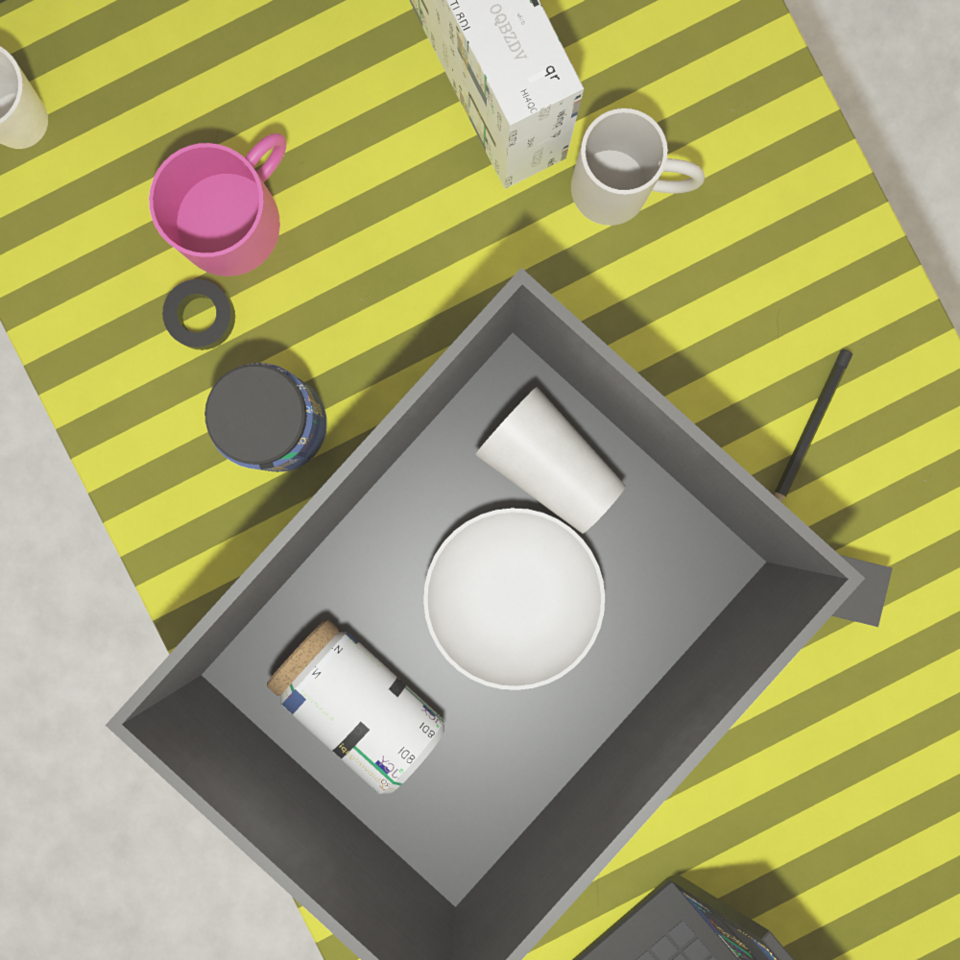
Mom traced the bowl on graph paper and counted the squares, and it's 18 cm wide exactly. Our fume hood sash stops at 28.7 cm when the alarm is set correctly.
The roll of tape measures 7.5 cm across.
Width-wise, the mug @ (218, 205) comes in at 12.4 cm.
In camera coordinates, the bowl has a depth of 121.1 cm.
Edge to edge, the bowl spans 18 cm.
